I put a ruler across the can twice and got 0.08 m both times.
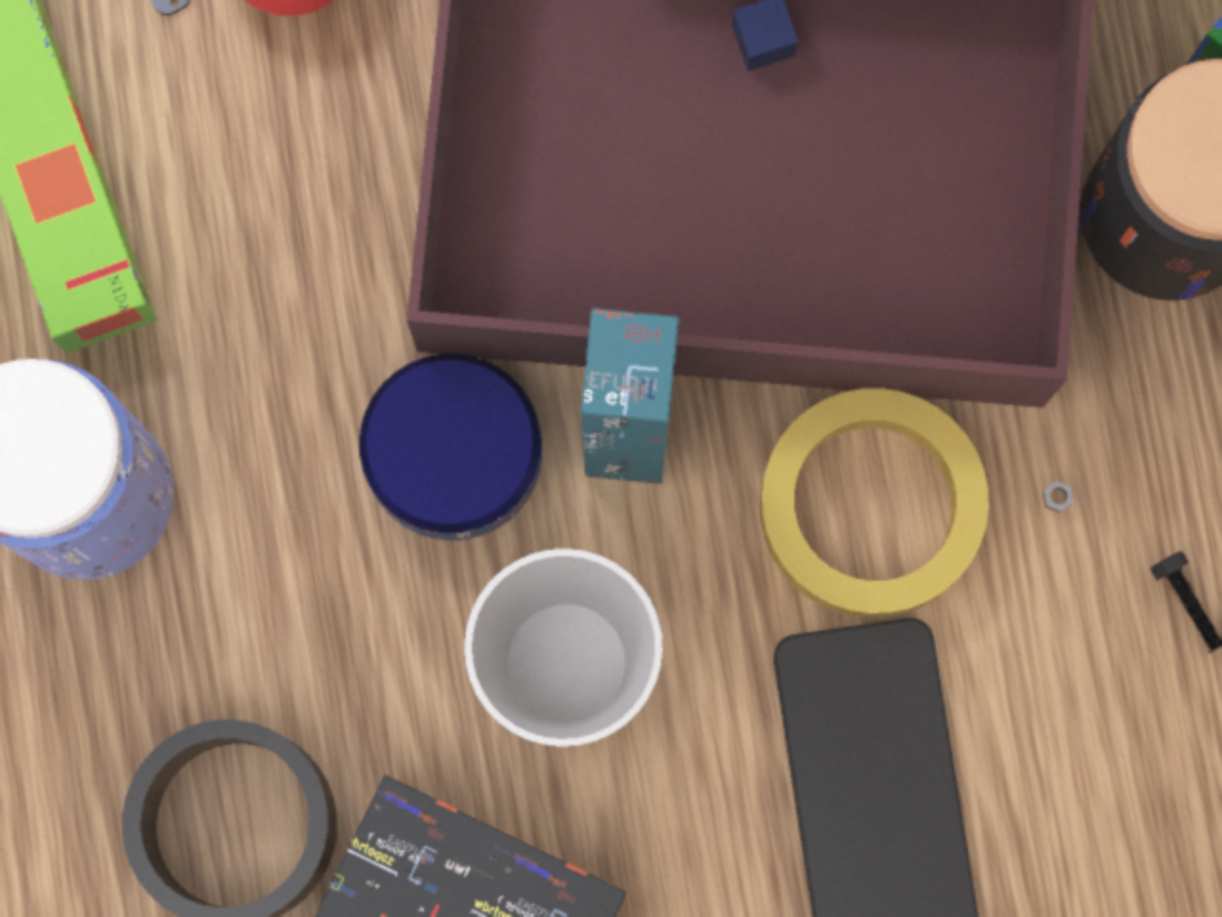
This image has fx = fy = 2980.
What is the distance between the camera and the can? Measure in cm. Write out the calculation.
Actual size ≈ 8.0 cm, as given
Edge pixels: (359, 447), (541, 447)
Size in pixels = 541 − 359 = 182 px
Depth = focal length × actual size ÷ size in pixels = 2980 × 8.0 ÷ 182 = 131.0 cm
